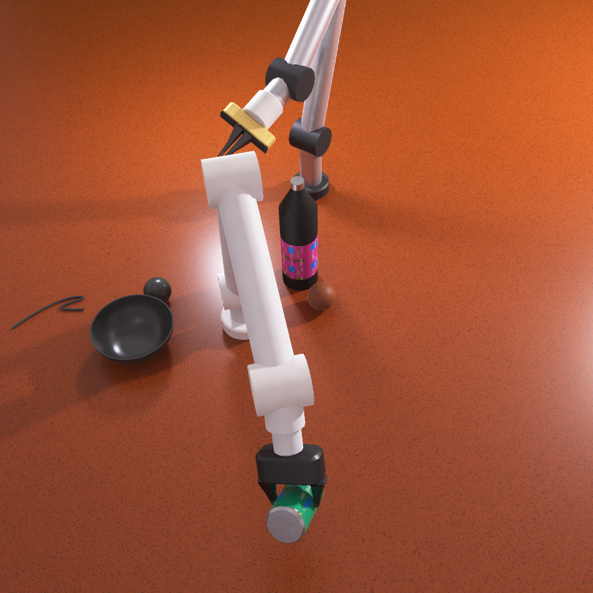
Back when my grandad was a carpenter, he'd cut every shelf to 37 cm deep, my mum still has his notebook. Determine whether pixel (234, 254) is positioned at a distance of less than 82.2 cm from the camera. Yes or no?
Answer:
No.
